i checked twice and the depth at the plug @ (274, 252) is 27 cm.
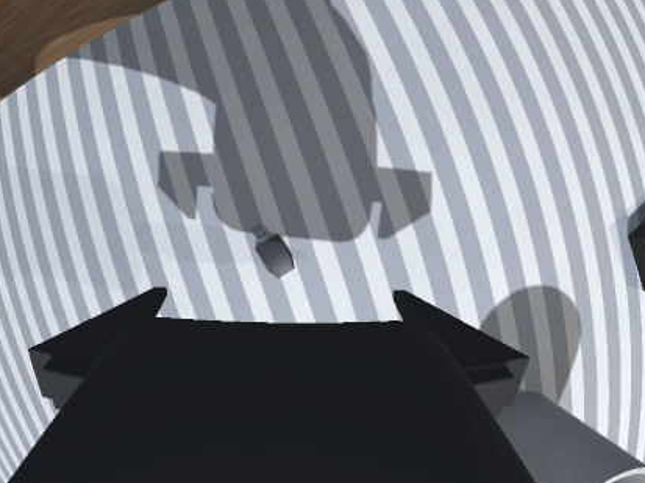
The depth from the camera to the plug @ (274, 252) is 27 cm.
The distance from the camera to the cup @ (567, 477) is 16 cm.
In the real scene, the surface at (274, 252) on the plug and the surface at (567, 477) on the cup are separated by 24 cm, point to point.
